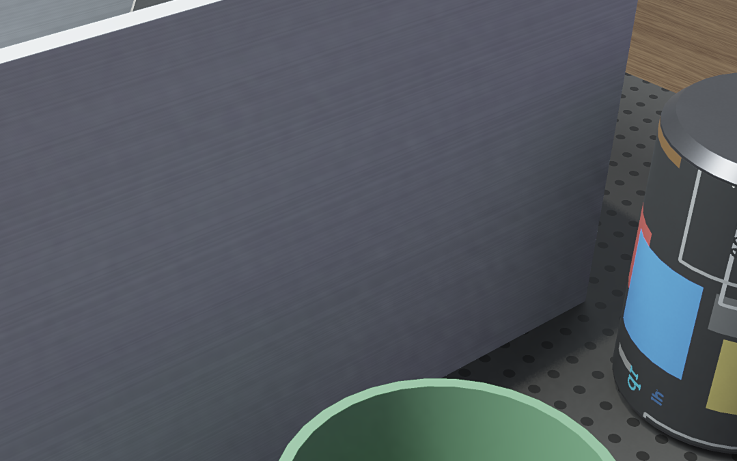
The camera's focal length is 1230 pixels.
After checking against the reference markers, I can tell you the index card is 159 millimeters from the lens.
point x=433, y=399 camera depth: 325 millimeters
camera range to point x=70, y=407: 333 millimeters
